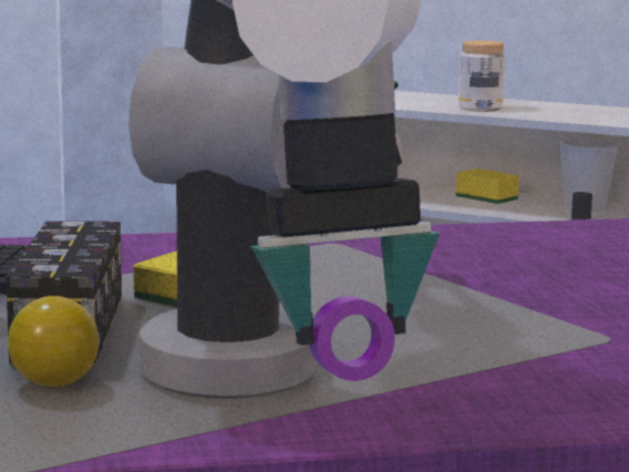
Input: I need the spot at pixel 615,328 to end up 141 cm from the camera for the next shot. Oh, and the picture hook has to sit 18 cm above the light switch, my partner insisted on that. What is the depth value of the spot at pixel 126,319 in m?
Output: approx. 1.193 m
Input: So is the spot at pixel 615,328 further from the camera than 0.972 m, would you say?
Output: yes
